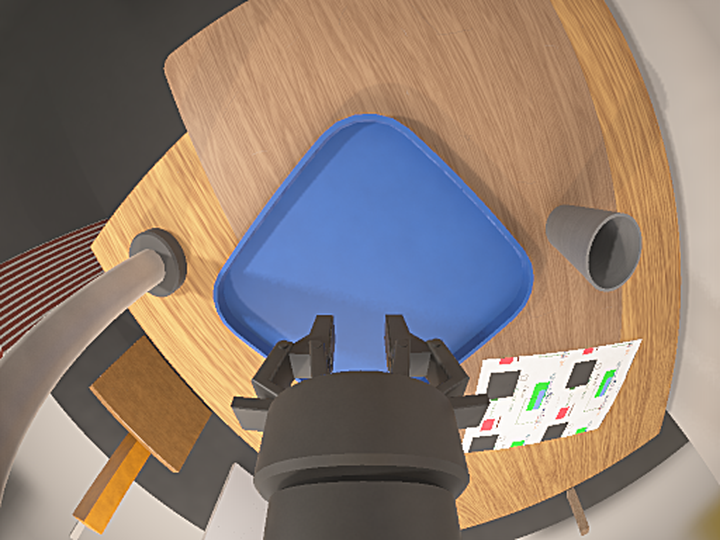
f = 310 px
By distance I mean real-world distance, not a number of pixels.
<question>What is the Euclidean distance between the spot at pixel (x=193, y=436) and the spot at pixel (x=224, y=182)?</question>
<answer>1911 mm</answer>
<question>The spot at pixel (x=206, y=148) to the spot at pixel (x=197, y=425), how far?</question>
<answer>1960 mm</answer>
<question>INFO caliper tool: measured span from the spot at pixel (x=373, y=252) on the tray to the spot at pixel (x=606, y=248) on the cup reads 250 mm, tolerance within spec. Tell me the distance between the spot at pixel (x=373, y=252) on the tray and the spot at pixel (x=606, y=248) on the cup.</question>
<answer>250 mm</answer>
